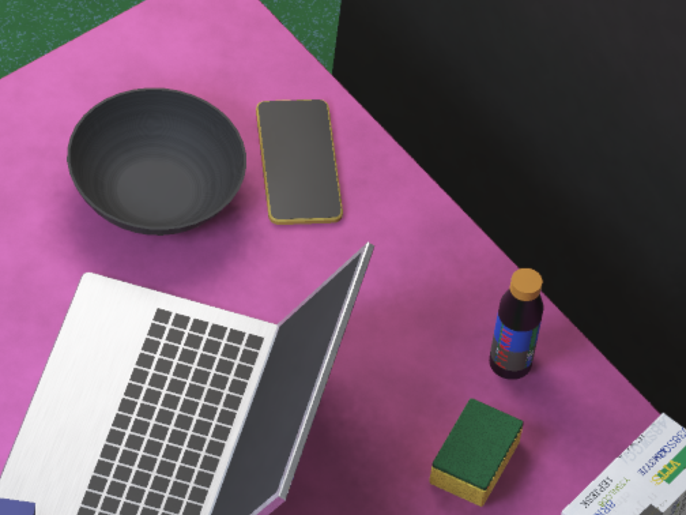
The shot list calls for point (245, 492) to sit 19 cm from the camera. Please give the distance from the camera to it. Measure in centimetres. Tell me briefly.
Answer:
380 cm, roughly.
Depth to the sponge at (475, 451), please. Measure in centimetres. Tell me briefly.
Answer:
Close to 392 cm.
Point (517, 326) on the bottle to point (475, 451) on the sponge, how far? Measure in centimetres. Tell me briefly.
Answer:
Somewhere around 13 cm.
